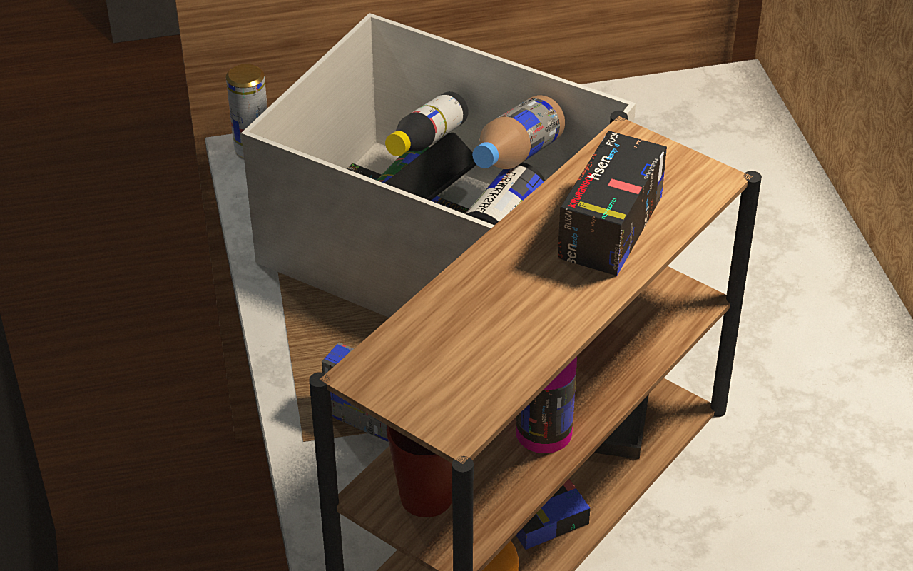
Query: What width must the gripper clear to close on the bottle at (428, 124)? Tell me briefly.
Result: roughly 0.05 meters
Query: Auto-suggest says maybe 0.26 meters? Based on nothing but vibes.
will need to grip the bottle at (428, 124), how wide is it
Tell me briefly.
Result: The bottle at (428, 124): about 0.05 meters.
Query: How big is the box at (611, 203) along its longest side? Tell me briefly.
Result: It comes to about 0.15 meters.
